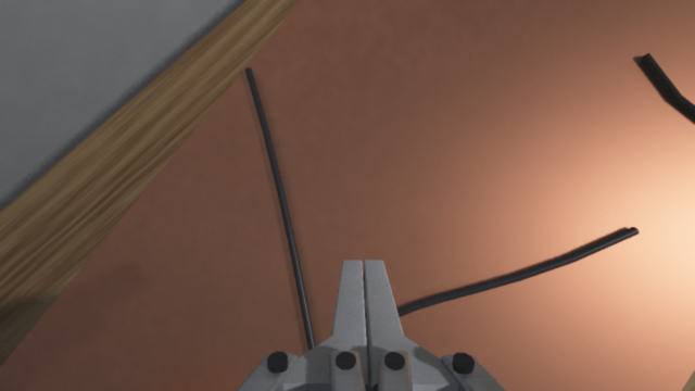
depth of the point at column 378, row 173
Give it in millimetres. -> 265
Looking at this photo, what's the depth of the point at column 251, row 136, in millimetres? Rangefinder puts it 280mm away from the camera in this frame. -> 280
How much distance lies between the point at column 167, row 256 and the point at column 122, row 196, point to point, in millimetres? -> 72
